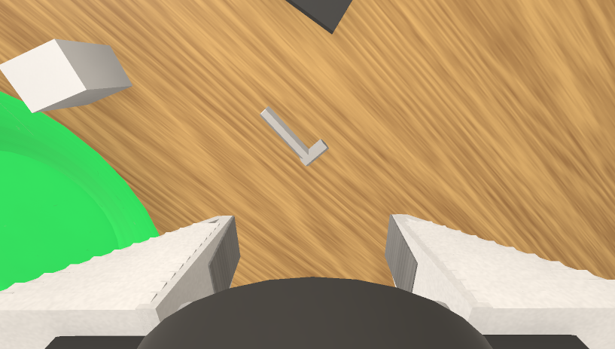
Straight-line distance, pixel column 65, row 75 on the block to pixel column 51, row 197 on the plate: 9 cm.
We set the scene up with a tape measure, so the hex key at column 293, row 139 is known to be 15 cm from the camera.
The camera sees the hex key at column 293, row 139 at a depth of 15 cm.
